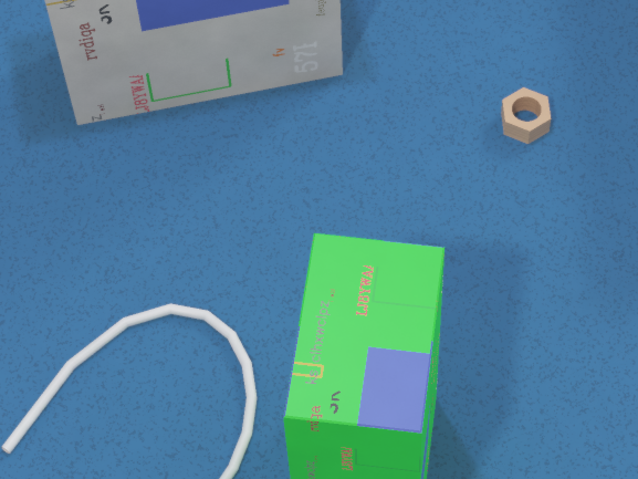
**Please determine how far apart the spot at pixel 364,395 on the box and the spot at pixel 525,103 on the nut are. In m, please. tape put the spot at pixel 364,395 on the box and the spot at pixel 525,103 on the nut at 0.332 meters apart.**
0.332 meters

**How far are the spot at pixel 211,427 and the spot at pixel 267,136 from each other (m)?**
0.194 meters

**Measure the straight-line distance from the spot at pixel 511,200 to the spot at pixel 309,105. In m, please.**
0.14 meters

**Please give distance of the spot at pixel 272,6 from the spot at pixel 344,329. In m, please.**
0.274 meters

